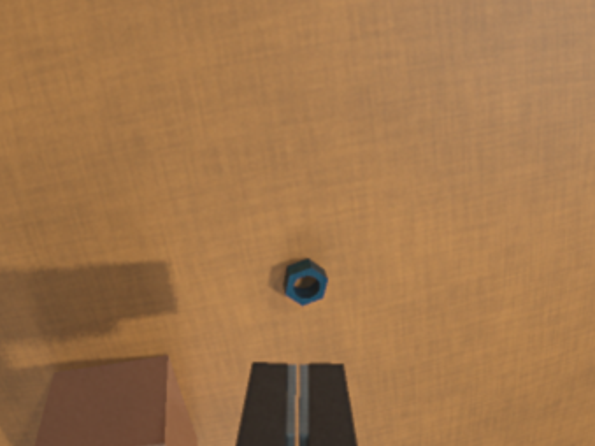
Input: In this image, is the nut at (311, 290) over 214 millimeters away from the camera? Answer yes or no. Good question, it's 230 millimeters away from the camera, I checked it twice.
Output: yes
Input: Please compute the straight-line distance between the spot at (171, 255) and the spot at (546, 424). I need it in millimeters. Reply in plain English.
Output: Straight line: 230 millimeters.
